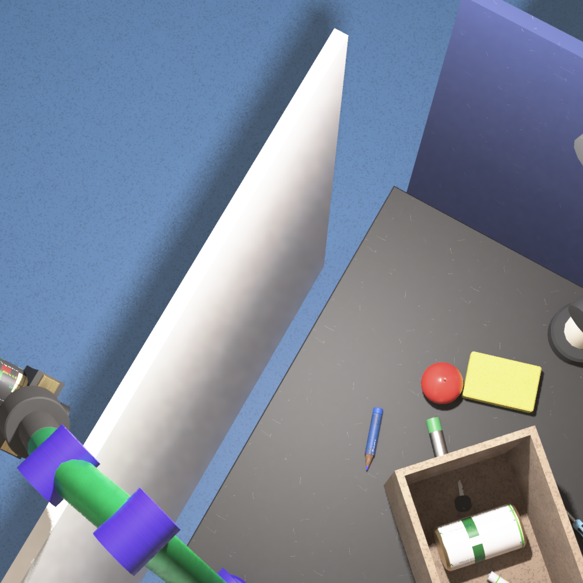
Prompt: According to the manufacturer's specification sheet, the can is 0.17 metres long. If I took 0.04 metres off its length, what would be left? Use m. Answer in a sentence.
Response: That comes to 0.13 metres.

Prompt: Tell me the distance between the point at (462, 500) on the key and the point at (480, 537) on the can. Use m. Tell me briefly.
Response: Straight line: 0.12 metres.

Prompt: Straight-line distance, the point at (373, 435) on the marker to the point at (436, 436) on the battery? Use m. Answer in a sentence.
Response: It comes to 0.13 metres.

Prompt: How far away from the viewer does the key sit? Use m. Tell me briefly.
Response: 2.74 metres.

